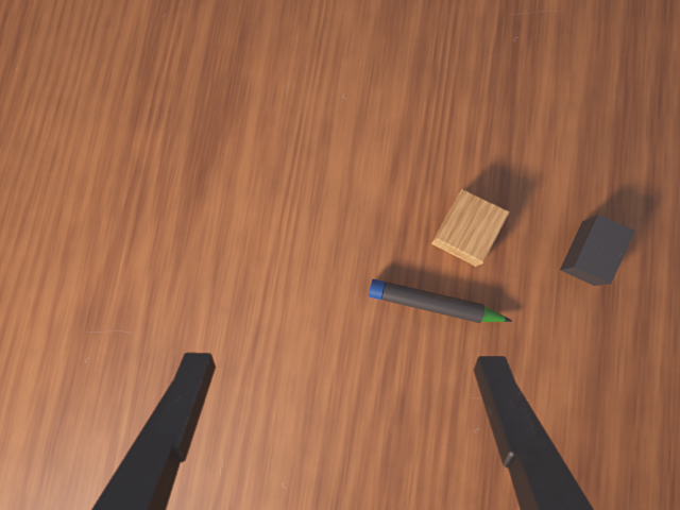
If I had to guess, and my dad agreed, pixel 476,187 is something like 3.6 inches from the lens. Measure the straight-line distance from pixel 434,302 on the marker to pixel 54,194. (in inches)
16.9 inches
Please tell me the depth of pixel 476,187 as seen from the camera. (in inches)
15.1 inches
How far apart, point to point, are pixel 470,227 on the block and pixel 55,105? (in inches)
19.1 inches
